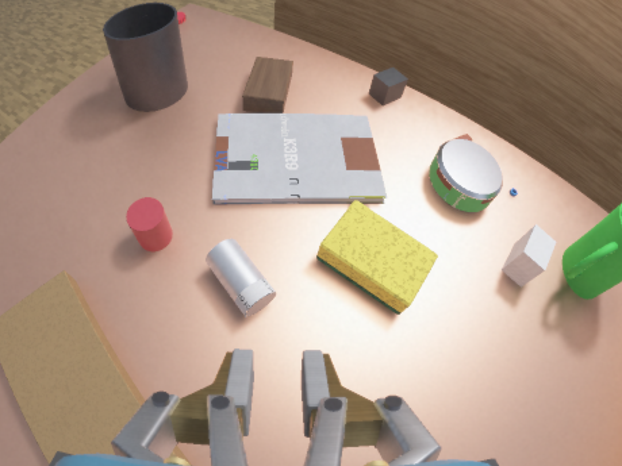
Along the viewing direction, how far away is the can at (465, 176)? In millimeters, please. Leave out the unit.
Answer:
382
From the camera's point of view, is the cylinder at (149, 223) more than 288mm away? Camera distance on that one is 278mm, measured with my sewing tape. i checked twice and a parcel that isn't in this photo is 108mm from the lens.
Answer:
no
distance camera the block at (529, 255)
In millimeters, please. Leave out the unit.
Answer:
304
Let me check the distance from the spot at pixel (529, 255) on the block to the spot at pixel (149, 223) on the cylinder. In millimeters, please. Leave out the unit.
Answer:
326
